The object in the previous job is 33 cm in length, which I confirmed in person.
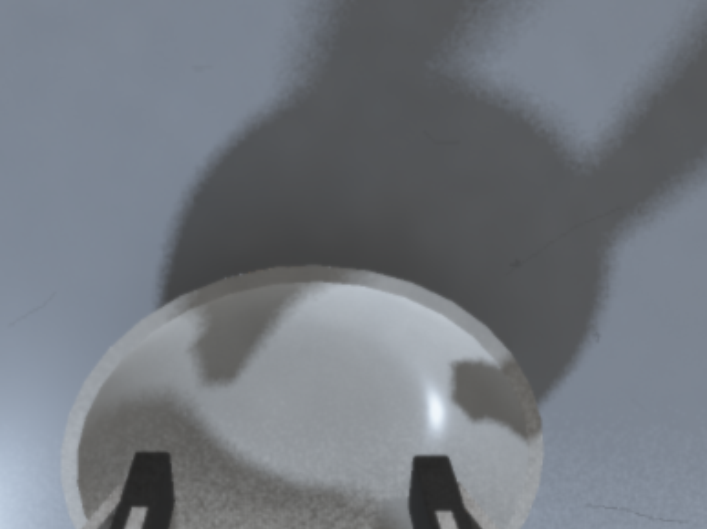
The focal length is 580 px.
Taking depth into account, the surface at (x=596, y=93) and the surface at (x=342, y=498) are 10.6 cm apart.
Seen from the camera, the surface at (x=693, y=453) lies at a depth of 16.1 cm.
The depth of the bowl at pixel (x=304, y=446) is 13.8 cm.
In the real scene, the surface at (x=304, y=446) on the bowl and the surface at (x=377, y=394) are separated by 2.1 cm, point to point.
